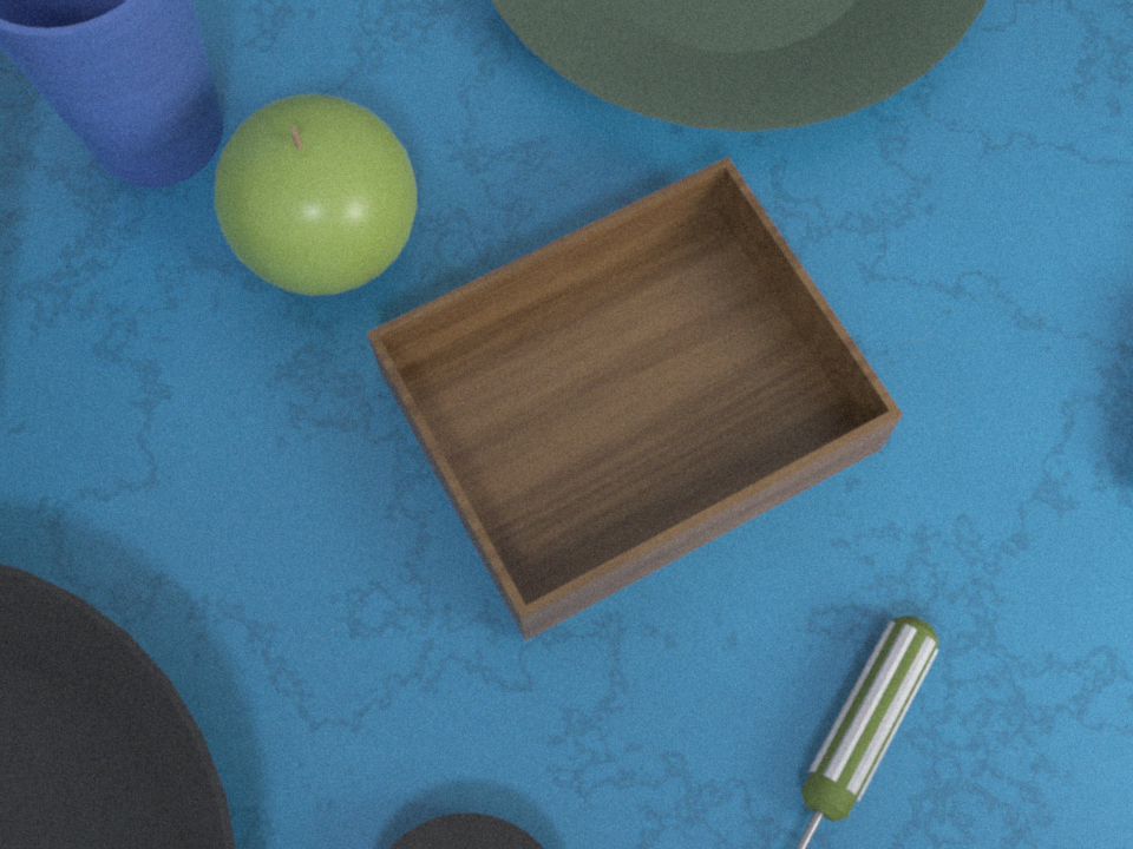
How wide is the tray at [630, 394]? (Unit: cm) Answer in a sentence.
The physical width of the tray at [630, 394] comes out to 15 centimetres.
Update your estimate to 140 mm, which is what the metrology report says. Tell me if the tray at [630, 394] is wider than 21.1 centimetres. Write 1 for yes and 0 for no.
0
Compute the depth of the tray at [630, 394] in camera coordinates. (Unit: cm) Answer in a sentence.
The distance between the lens and the tray at [630, 394] is 47.5 centimetres.
